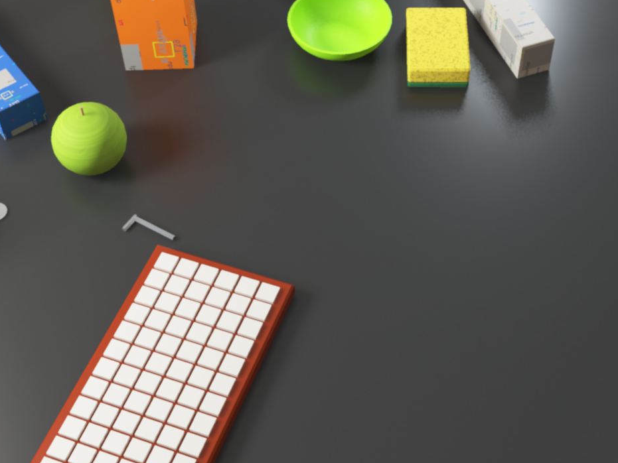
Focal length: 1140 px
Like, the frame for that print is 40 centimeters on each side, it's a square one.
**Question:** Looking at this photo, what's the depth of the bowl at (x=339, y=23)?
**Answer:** approx. 118.7 centimeters

